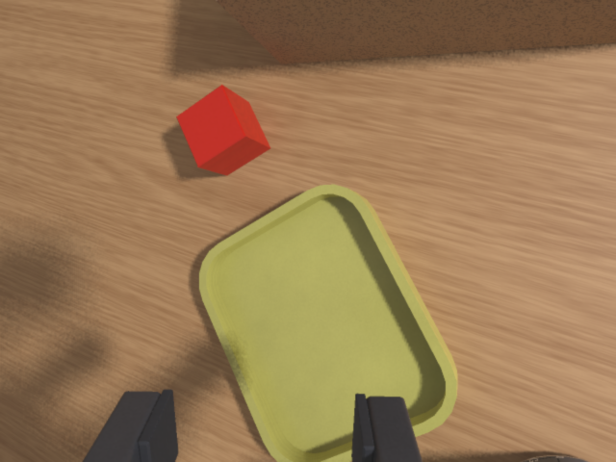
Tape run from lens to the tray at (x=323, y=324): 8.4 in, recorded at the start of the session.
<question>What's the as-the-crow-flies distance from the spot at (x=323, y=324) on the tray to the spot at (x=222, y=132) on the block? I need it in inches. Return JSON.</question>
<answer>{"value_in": 4}</answer>
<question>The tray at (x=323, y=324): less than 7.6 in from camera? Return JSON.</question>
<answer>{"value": false}</answer>
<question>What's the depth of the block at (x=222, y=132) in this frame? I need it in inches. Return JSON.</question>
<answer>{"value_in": 8.1}</answer>
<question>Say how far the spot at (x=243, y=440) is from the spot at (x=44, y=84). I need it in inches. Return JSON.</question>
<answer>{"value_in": 9.8}</answer>
